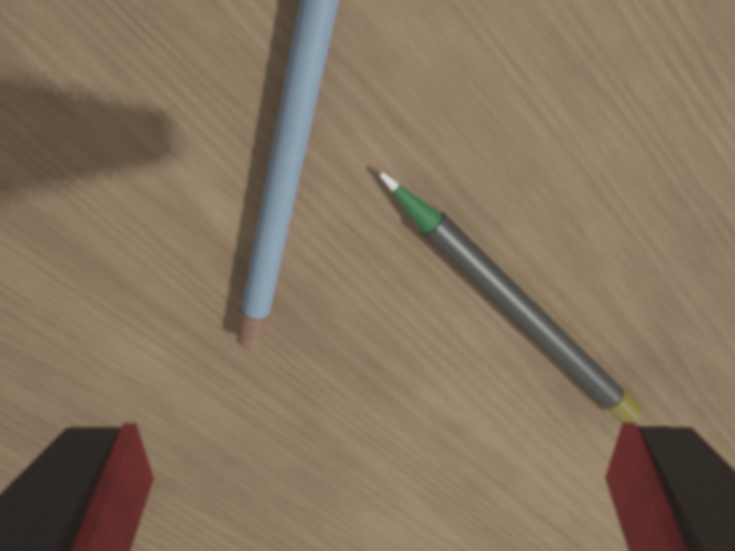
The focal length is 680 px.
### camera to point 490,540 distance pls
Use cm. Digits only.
26.2

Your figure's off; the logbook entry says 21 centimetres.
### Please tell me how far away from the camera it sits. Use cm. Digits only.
21

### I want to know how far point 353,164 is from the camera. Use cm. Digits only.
13.8

